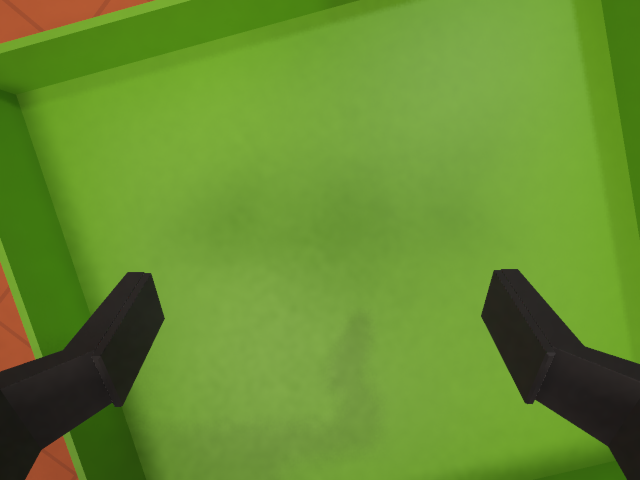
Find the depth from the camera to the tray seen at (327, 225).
Measured from the camera, the tray seen at (327, 225) is 16.1 centimeters away.
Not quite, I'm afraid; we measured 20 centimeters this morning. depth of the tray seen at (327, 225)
The camera is separated from the tray seen at (327, 225) by 20 centimeters.
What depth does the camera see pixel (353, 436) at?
In camera coordinates, pixel (353, 436) has a depth of 21.4 centimeters.
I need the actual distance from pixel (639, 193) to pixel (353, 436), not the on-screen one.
The segment joining pixel (639, 193) and pixel (353, 436) has a length of 19.3 centimeters.
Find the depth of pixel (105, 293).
The range from the camera to pixel (105, 293) is 20.5 centimeters.
